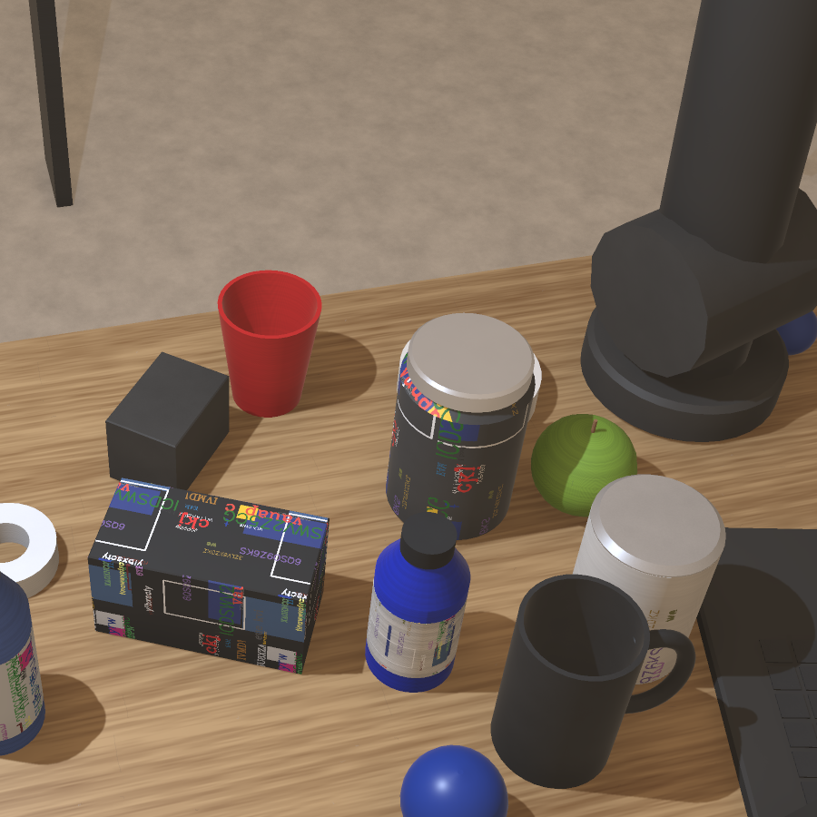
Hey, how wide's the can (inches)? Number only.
2.8
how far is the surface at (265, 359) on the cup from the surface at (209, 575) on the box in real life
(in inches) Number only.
7.5
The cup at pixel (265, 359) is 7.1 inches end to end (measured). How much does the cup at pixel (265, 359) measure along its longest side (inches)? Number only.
7.1
